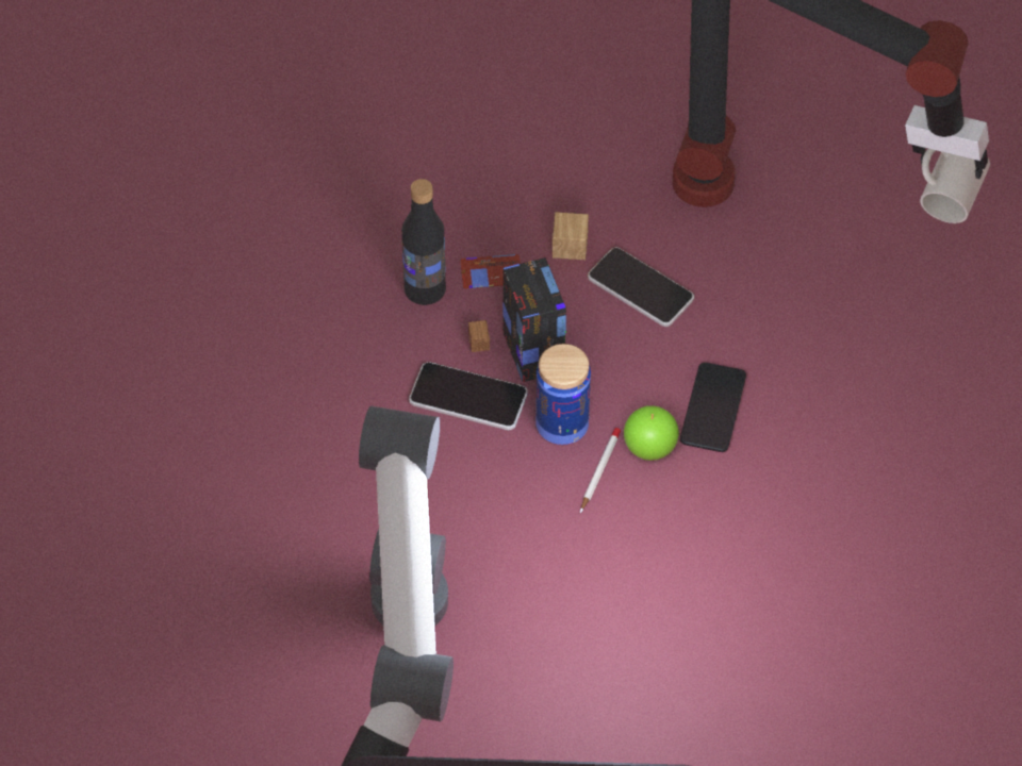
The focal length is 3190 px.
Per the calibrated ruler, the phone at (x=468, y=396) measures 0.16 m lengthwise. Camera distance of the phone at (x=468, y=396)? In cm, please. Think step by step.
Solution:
Real size = 16.0 cm, as given
Endpoints: (415, 382), (521, 409)
Size in the image = √((521 - 415)² + (409 - 382)²) = 109 px
Depth = focal length × real size / size in the image = 3190 × 16.0 / 109 = 468.3 cm
